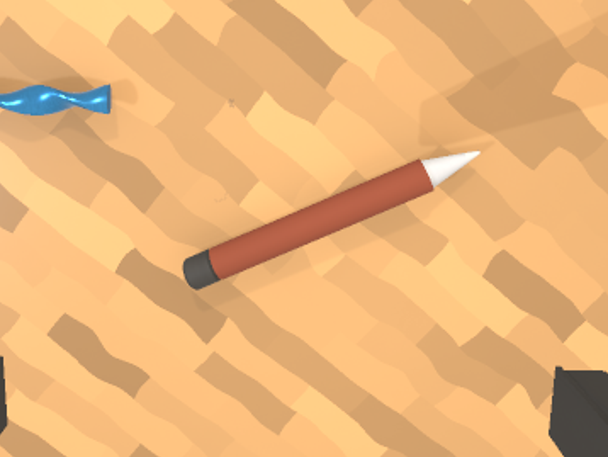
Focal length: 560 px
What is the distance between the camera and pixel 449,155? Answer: 0.171 meters
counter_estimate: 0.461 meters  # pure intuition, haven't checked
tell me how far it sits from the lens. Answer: 0.171 meters
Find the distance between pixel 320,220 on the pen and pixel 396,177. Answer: 0.026 meters
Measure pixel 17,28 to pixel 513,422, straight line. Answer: 0.204 meters
